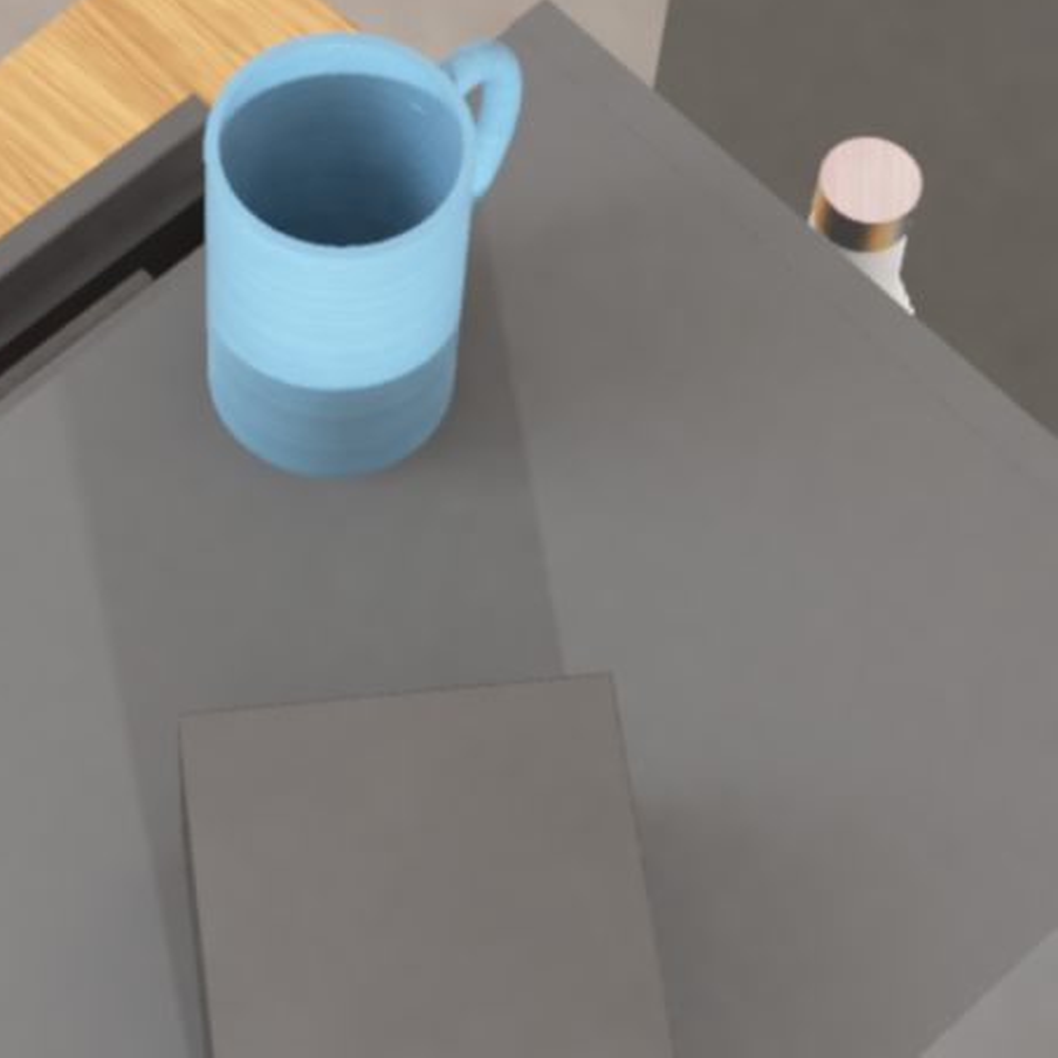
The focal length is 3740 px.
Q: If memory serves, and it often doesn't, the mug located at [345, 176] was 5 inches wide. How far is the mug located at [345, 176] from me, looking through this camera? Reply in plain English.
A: The depth of the mug located at [345, 176] is 37.9 inches.
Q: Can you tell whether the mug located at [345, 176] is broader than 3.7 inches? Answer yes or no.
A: No
